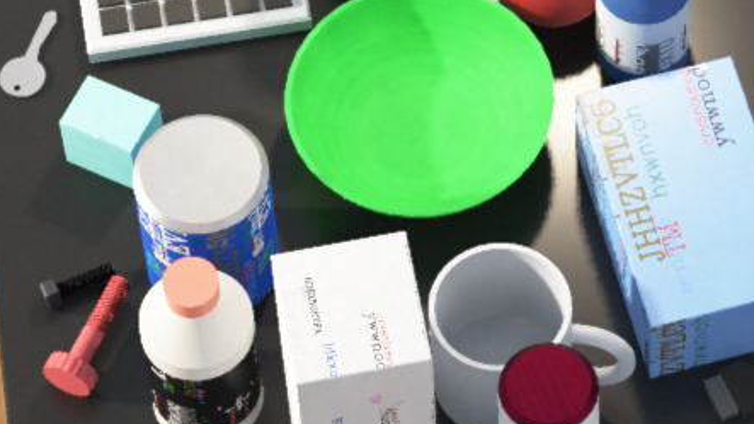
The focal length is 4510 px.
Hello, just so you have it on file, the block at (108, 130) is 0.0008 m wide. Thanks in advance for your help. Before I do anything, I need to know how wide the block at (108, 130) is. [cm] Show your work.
0.0008 m can't be right, so I'll go by the picture.
Distance from the camera ≈ 254.3 cm
Opposite edges: (66, 112), (142, 145)
Apparent size = √((142 - 66)² + (145 - 112)²) = 83 px
Physical size = distance from the camera · apparent size / focal length = 254.3 · 83 / 4510 = 4.7 cm
